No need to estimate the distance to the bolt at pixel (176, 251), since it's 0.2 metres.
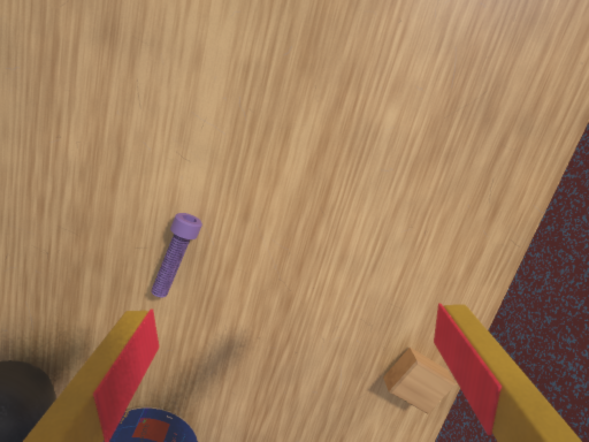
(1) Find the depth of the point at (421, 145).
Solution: About 0.199 metres
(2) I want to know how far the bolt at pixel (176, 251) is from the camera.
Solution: 0.2 metres
